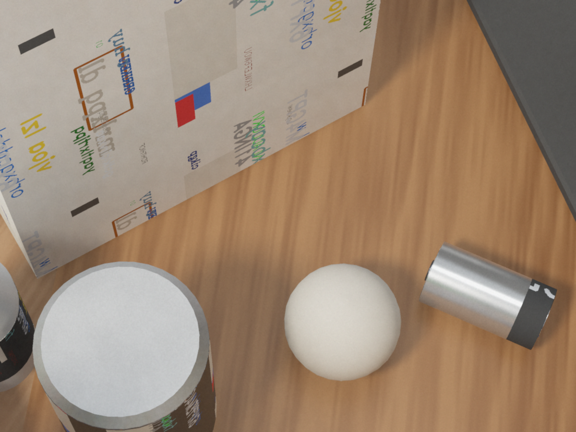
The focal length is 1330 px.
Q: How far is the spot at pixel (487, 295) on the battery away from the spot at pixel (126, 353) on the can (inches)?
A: About 7.6in.
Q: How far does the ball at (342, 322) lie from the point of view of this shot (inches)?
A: About 24.3in.
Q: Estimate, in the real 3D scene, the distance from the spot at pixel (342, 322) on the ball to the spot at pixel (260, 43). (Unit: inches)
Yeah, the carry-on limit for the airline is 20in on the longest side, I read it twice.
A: About 5.3in.
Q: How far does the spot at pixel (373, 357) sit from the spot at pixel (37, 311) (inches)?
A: About 6.9in.
